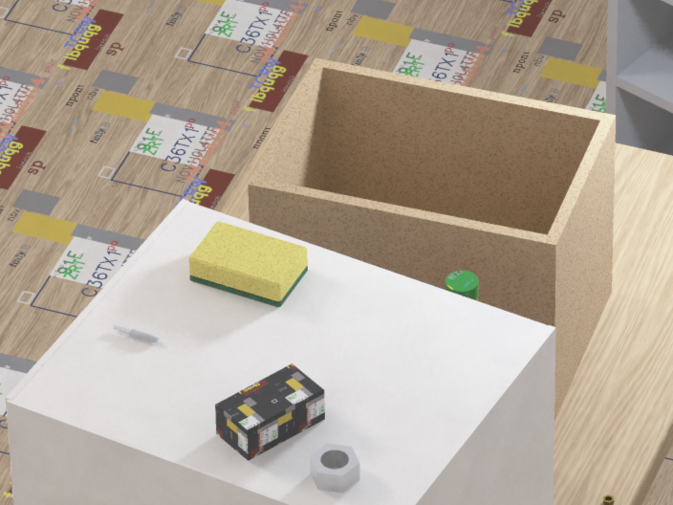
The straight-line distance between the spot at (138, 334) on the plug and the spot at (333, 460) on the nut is 0.25 meters.
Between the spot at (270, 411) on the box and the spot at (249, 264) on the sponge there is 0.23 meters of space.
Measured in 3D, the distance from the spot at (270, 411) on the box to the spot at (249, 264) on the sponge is 0.23 meters.
